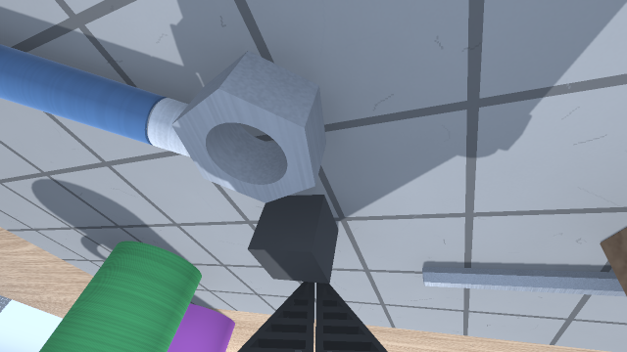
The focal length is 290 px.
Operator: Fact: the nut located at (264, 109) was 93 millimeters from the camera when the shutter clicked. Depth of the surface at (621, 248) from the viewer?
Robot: 136 millimeters
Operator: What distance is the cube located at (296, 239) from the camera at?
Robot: 148 millimeters
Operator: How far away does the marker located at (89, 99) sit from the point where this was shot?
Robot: 118 millimeters
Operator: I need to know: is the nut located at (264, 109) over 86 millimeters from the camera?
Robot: yes
